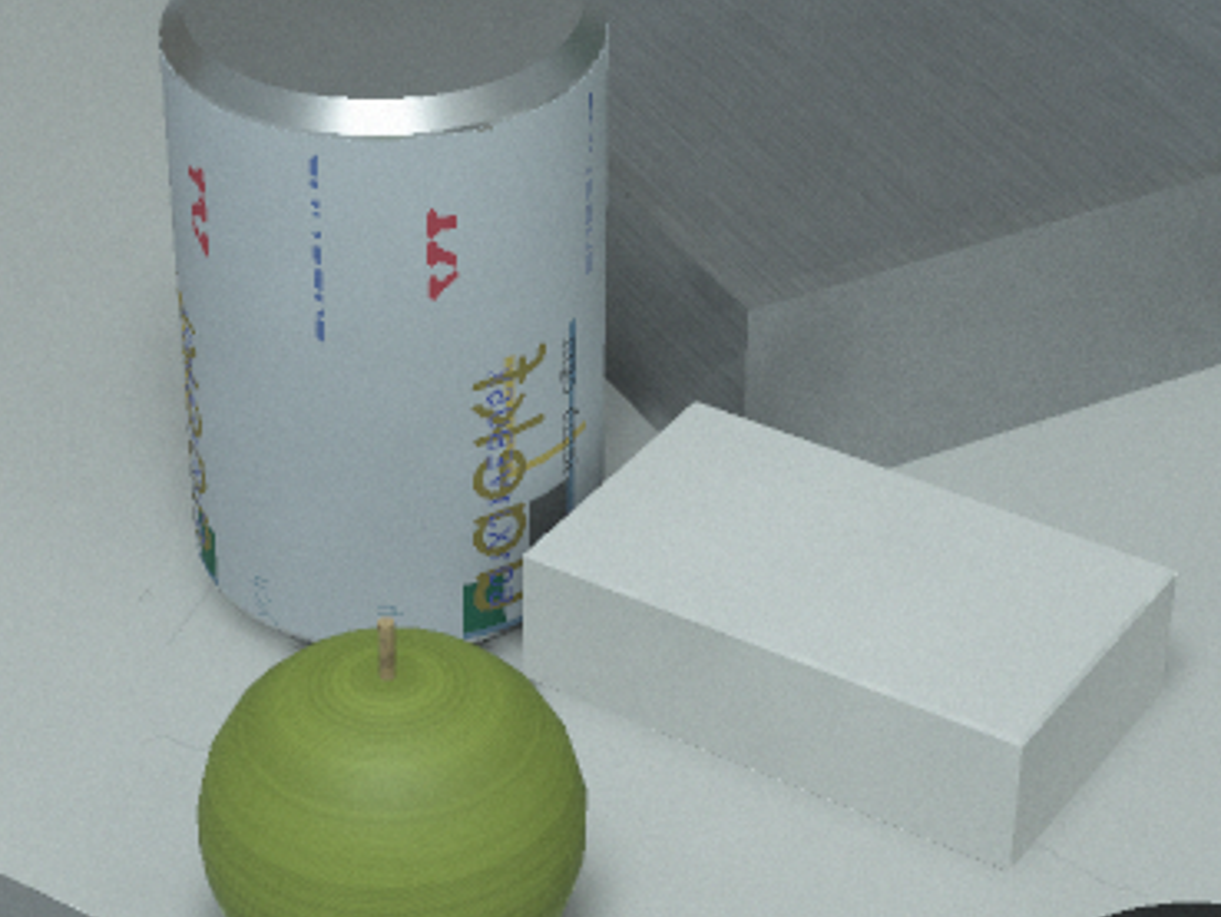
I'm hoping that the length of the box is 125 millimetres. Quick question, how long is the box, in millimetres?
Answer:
101 millimetres
